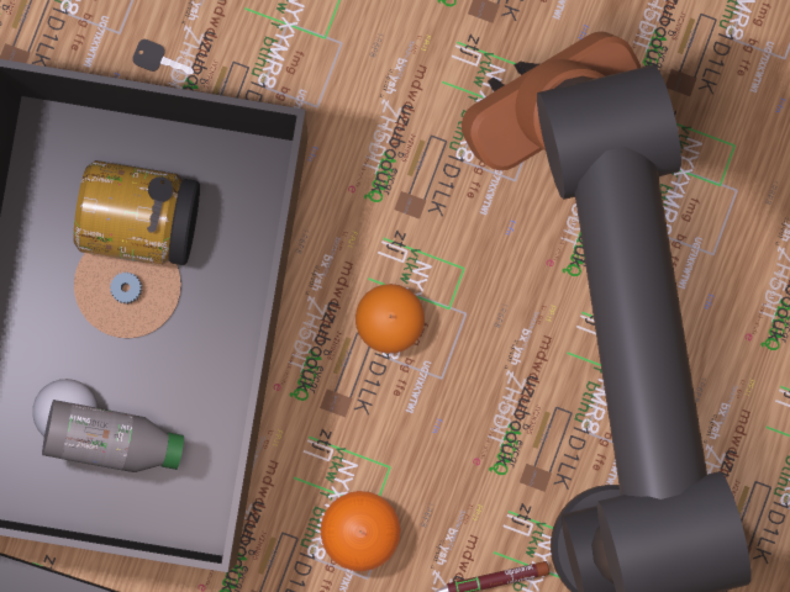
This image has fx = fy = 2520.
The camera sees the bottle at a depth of 6.9ft.
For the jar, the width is 0.3ft.
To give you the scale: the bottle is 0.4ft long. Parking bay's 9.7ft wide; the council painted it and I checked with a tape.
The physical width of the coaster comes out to 0.3ft.
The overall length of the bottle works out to 0.4ft.
